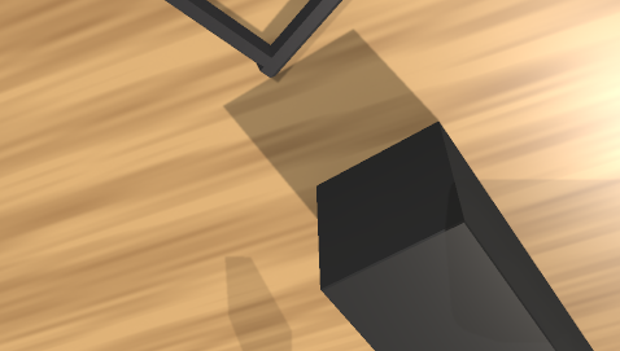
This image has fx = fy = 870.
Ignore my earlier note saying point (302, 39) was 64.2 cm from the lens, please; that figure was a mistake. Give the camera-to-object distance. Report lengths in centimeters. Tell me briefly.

Close to 20.4 cm.

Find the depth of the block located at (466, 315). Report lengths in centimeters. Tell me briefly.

I'd say 20.8 cm.

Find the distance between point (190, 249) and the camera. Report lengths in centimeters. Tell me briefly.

Somewhere near 24.8 cm.

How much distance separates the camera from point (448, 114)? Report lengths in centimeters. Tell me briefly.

22.3 cm.

